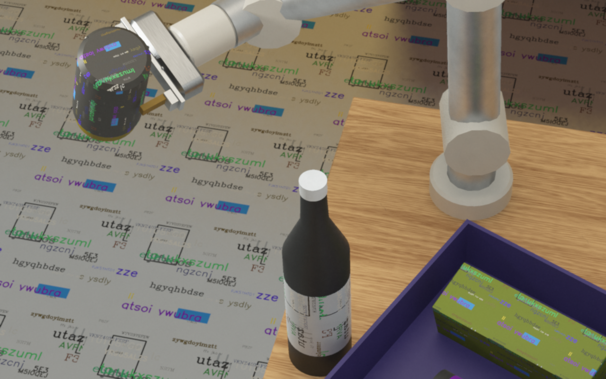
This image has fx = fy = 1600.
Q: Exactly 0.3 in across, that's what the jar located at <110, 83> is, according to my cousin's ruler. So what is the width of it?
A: It looks closer to 0.3 feet, so I'd double-check that 0.3 in.
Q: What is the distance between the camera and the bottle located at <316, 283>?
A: 5.8 feet
